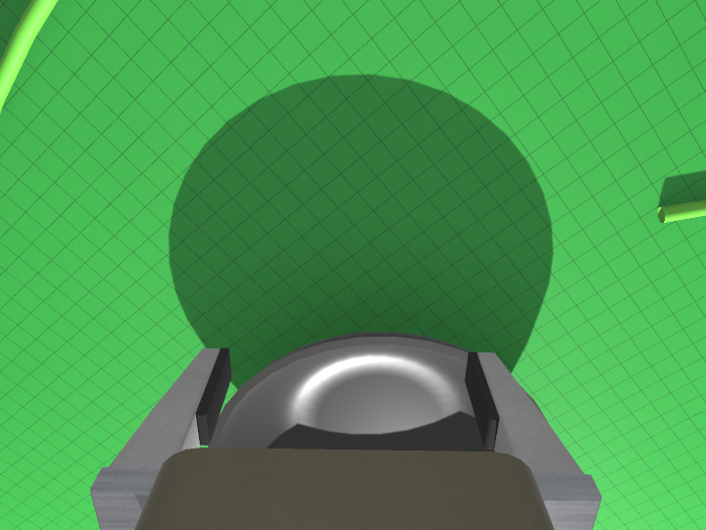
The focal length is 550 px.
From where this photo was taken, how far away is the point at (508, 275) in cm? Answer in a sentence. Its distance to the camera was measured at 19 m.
I think there's been a mix-up: it looks like 18.8 centimetres, not 19 m.

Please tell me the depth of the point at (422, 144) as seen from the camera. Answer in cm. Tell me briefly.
Looks like 16.8 centimetres.

